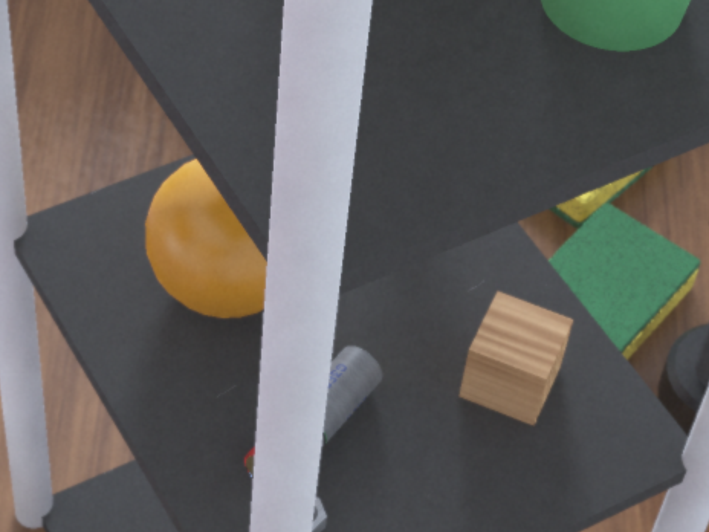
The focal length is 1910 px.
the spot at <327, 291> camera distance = 53.2 cm
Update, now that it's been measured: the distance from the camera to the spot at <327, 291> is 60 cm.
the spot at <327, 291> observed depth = 60 cm
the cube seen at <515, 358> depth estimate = 89.2 cm
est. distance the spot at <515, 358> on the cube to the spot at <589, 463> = 6.3 cm
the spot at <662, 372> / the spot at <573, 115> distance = 62.5 cm
